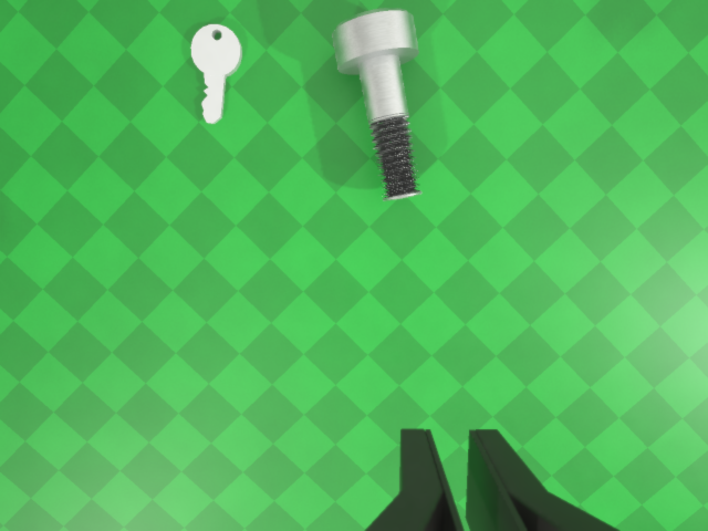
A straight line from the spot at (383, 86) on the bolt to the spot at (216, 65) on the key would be 6.9 centimeters long.
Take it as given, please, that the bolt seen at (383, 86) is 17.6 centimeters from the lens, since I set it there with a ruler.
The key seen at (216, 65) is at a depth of 19.4 centimeters.
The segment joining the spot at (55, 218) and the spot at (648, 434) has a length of 27.4 centimeters.
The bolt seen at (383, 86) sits 17.6 centimeters from the camera.
